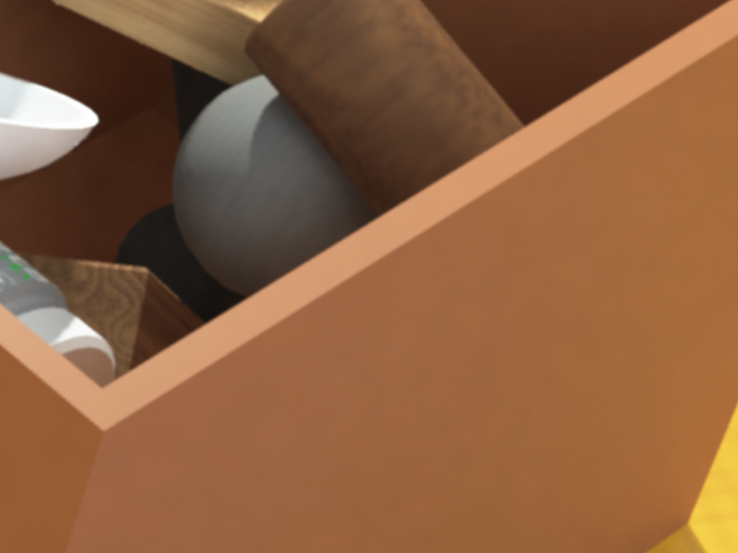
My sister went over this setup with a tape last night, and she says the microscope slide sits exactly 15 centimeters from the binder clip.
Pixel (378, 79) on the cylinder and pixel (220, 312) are 11 centimeters apart.
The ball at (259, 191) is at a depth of 140 centimeters.
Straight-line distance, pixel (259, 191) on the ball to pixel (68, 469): 20 centimeters.
